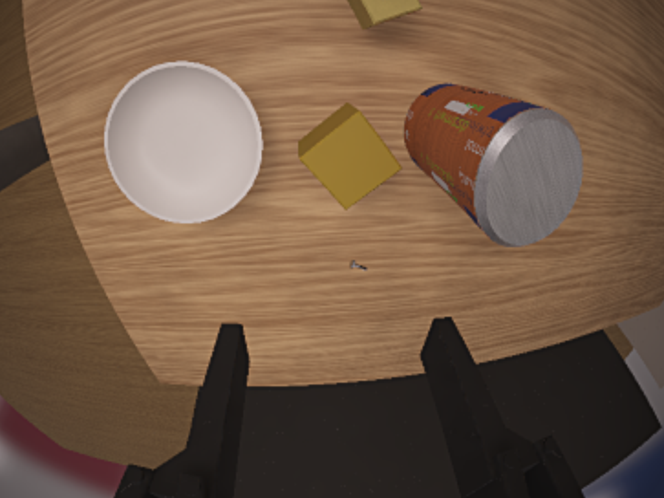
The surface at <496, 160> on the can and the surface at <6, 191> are 184.9 cm apart.
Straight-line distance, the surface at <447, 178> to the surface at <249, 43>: 15 cm.
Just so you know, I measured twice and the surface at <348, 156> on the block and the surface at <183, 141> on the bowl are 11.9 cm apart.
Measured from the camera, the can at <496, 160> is 11.5 cm away.
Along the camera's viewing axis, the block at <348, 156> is 17.5 cm out.
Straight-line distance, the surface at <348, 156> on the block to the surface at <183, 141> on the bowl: 11.9 cm.
